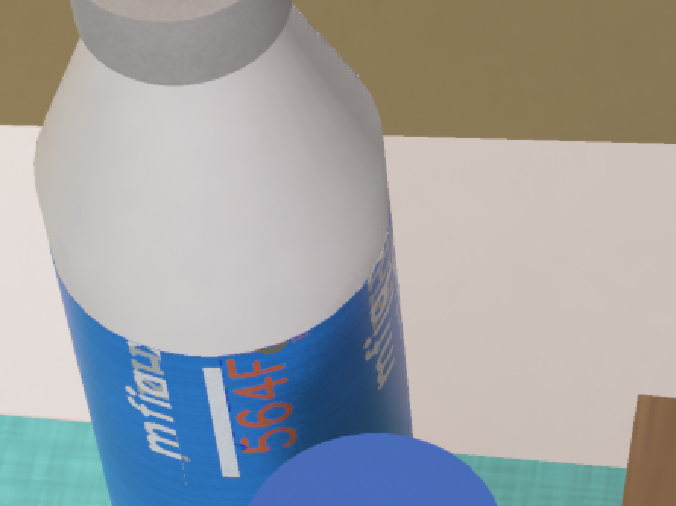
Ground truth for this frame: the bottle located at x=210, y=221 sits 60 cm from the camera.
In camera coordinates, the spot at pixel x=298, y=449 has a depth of 65.4 cm.
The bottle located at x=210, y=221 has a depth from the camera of 60 cm.
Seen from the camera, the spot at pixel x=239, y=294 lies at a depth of 60.9 cm.
